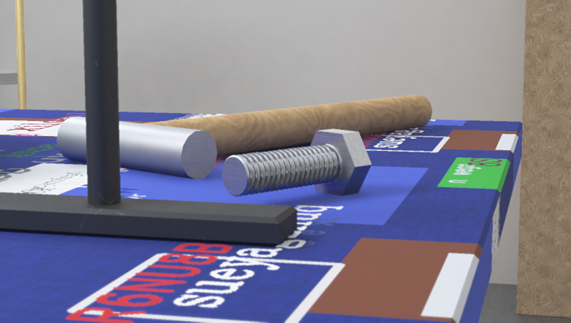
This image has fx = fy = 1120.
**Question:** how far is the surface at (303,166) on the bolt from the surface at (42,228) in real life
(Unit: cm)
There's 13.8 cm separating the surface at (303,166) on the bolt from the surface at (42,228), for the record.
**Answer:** The direct distance between the surface at (303,166) on the bolt and the surface at (42,228) works out to 13.8 cm.

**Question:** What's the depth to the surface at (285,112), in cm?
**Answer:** The camera sees the surface at (285,112) at a depth of 75.3 cm.

